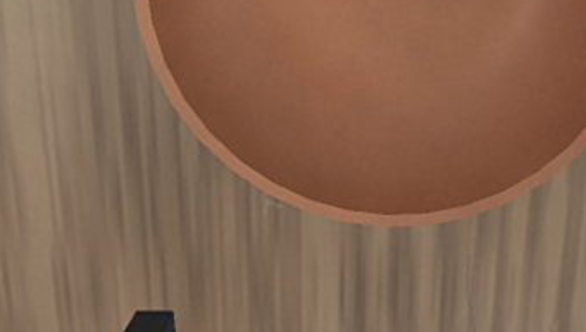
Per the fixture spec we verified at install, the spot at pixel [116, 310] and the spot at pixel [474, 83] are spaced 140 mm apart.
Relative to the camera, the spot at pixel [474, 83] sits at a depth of 247 mm.
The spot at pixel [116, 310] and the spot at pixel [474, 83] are 140 mm apart.
